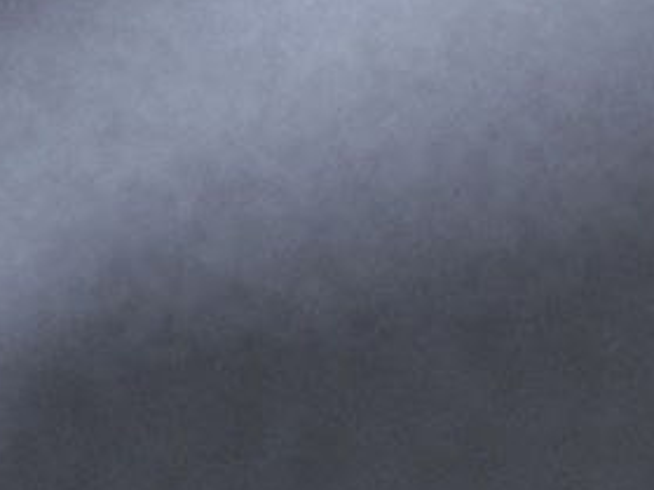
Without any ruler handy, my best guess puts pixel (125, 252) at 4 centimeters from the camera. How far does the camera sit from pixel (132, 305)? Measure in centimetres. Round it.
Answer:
4
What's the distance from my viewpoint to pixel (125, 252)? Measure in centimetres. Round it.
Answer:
5
